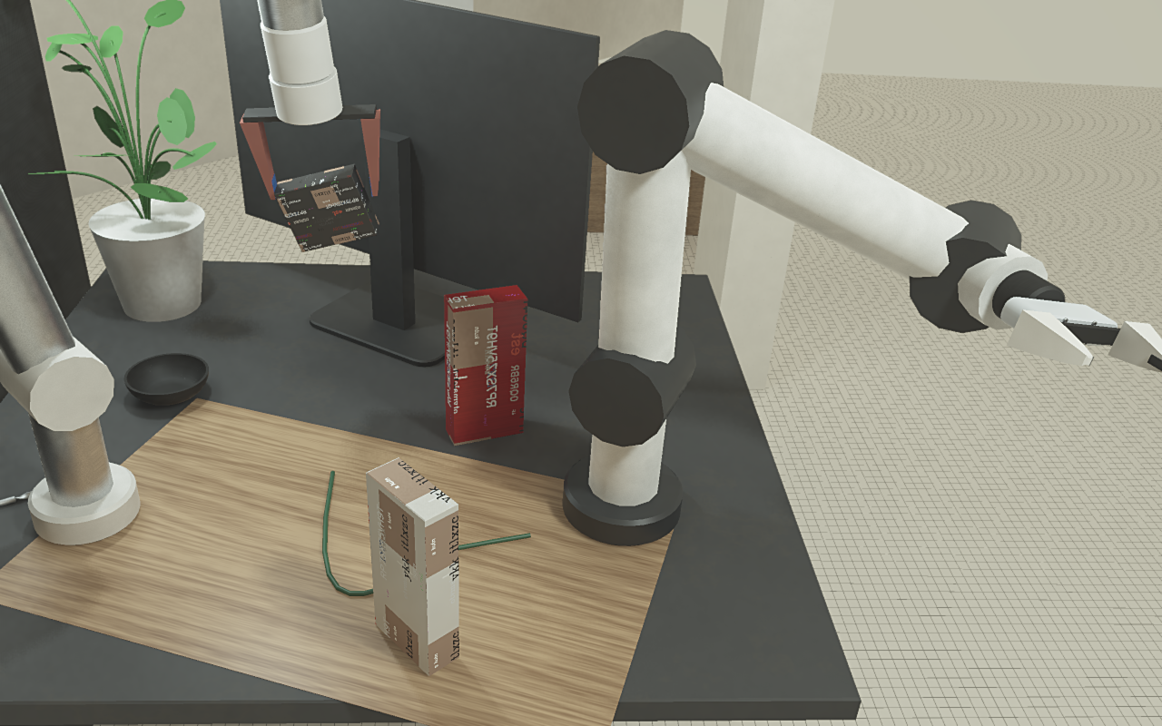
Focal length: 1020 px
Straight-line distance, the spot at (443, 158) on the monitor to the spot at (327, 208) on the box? 8.5 inches
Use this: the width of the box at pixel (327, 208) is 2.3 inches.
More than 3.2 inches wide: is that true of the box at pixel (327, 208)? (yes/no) no
